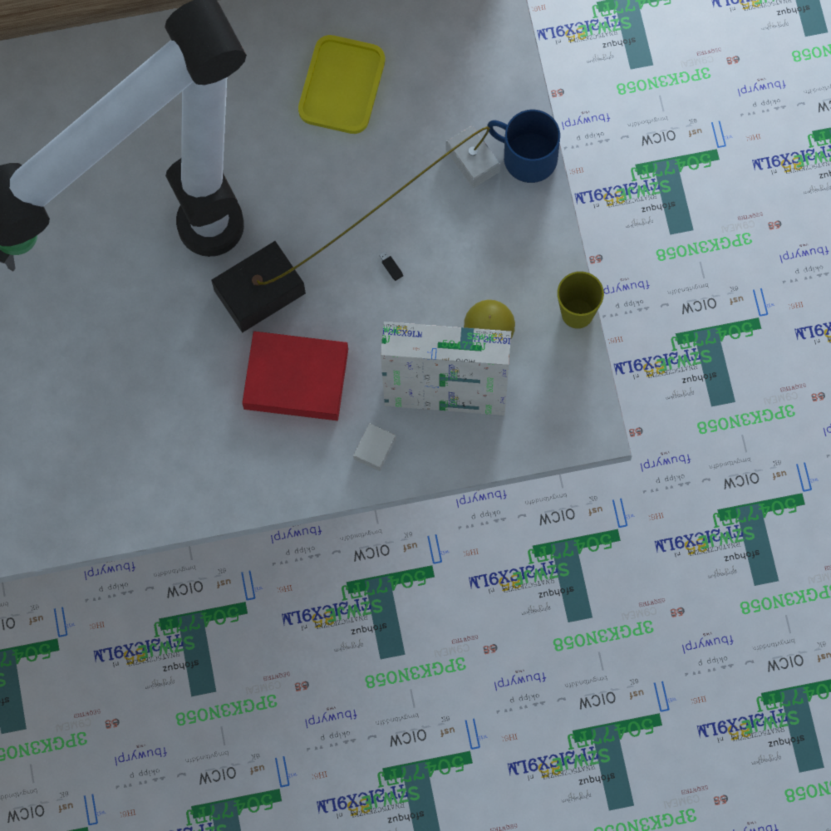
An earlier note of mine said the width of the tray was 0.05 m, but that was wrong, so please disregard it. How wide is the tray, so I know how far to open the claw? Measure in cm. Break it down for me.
Distance ≈ 432.5 cm
Edges: (307, 74), (375, 93)
Apparent size = √((375 - 307)² + (93 - 74)²) = 71 px
Focal length ≈ 2540 px
Physical size = distance × apparent size / focal length = 432.5 × 71 / 2540 = 12.1 cm
